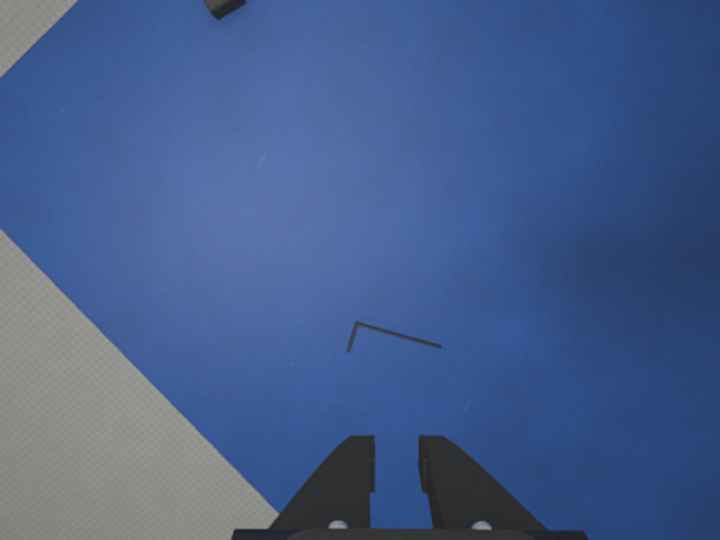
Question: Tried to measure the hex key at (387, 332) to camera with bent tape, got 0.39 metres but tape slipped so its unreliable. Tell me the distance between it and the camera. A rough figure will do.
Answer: About 0.41 metres.

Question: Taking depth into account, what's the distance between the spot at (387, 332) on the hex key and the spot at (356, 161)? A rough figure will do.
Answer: It's about 0.14 metres.

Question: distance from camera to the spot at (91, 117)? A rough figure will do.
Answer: Maybe 0.37 metres.

